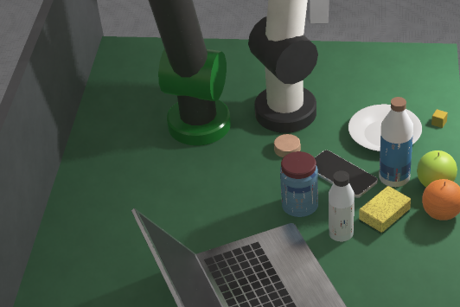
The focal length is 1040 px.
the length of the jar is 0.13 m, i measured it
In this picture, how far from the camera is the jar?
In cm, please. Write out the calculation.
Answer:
True span = 13.0 cm (given)
Edge pixels: (299, 151), (299, 216)
Span in the image = 216 - 151 = 65 px
Depth = focal length * true span / span in the image = 1040 * 13.0 / 65 = 208.0 cm
